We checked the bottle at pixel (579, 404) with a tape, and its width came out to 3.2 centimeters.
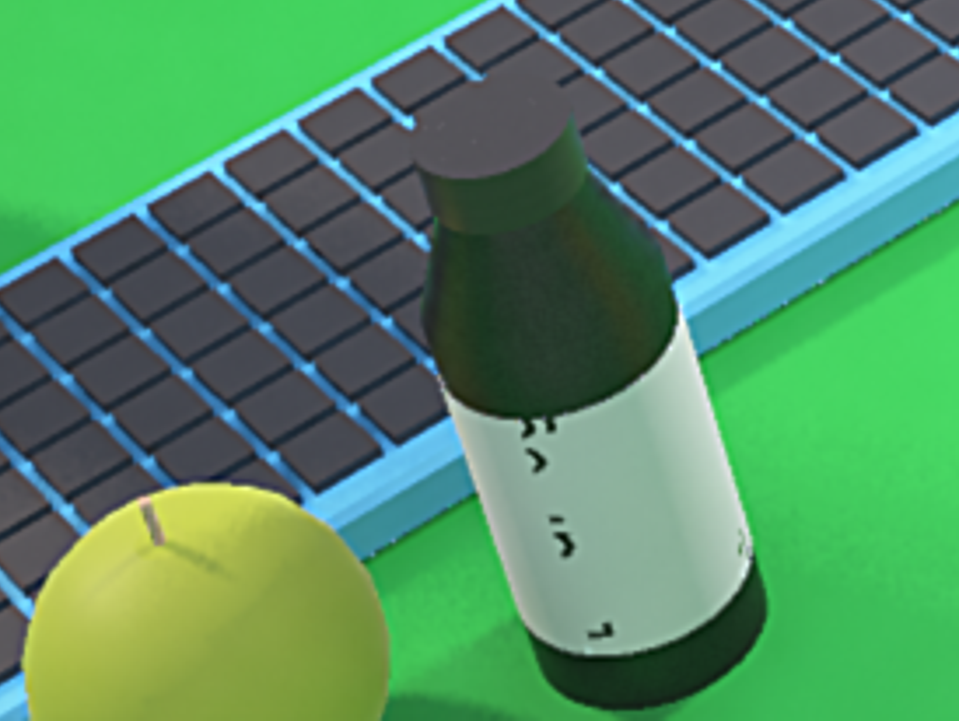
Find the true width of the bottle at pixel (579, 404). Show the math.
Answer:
True span ≈ 3.2 cm (your figure)
So the width is 3.2 cm.
